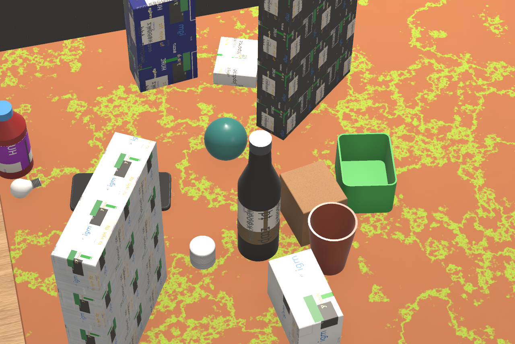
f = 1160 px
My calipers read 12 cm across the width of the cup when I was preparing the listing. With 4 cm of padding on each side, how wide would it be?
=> 20 cm
